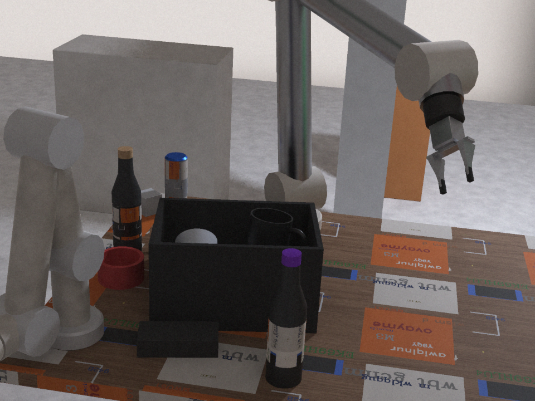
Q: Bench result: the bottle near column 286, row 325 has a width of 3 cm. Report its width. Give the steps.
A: Real size ~ 3.0 cm (given)
There's nothing to calculate: the width is 3.0 cm.
